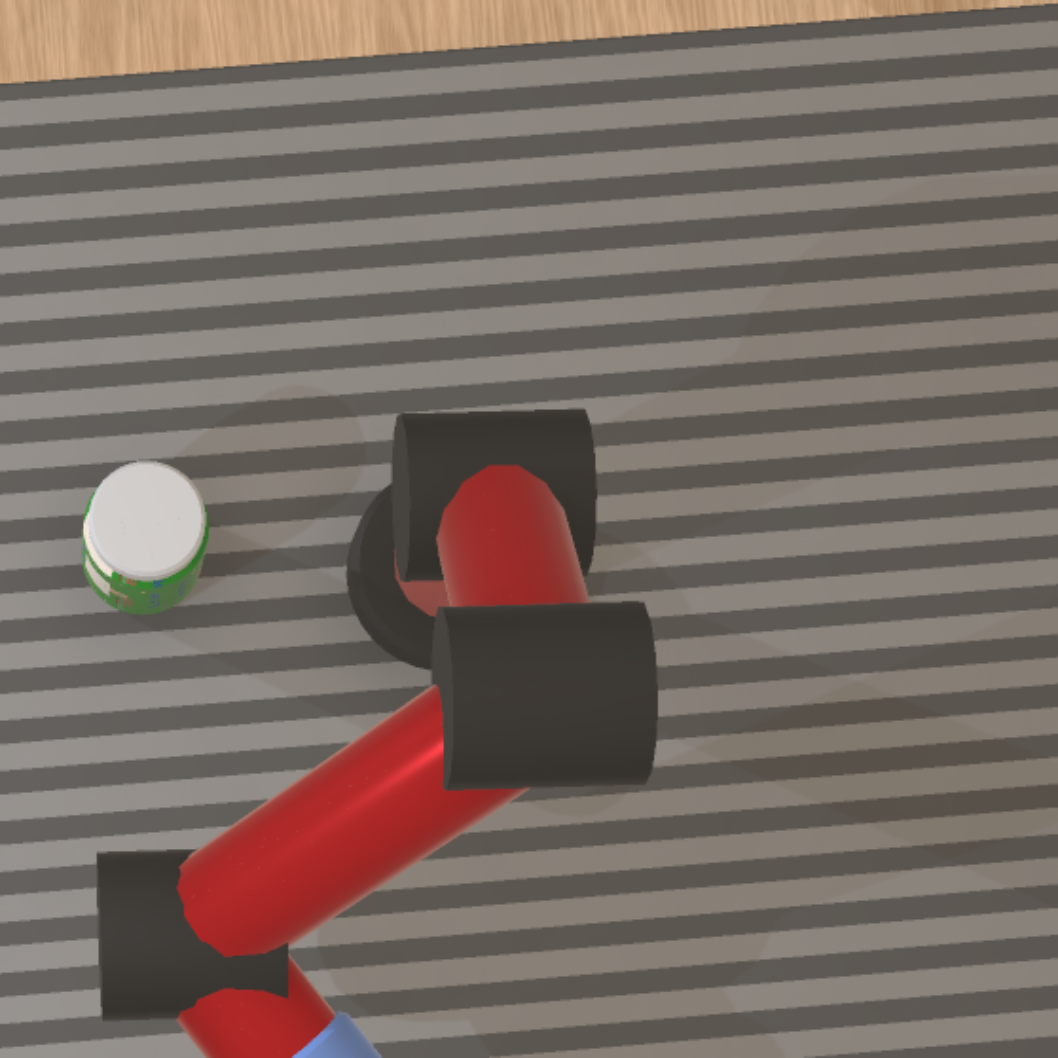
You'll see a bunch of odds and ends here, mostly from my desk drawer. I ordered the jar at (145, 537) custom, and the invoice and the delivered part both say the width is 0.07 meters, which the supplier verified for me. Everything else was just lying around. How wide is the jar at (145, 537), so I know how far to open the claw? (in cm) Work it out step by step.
Actual size = 7.0 cm (as stated)
Answer: 7.0 cm
